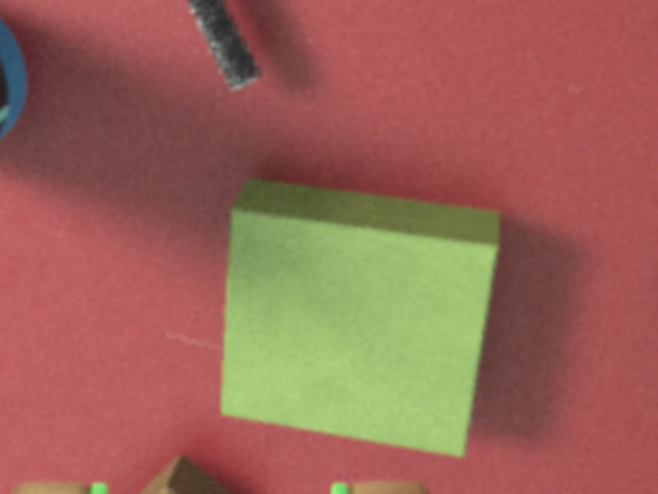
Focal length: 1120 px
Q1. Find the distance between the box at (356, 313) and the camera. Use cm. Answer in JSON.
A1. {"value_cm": 35}

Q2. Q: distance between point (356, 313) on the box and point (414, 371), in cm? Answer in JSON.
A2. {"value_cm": 2.6}

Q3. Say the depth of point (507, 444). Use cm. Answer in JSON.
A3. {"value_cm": 39.5}

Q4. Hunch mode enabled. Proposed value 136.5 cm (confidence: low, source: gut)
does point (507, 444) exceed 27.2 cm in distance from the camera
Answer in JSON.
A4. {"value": true}

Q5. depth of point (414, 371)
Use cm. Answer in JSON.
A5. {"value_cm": 35.6}

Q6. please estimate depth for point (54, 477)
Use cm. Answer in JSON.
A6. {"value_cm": 43.5}

